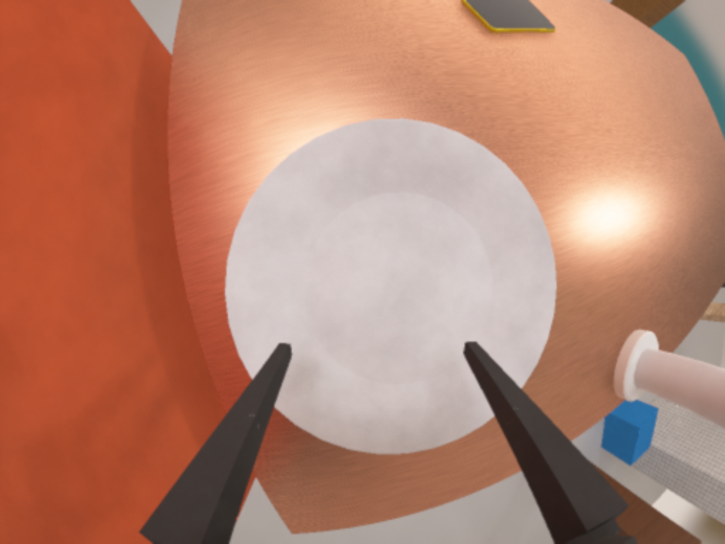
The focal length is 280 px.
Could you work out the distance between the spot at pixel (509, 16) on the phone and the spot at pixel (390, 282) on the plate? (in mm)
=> approx. 367 mm
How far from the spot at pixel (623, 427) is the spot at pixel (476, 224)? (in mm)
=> approx. 2041 mm
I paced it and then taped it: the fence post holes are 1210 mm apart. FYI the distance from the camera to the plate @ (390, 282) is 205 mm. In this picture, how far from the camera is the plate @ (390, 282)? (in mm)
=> 205 mm
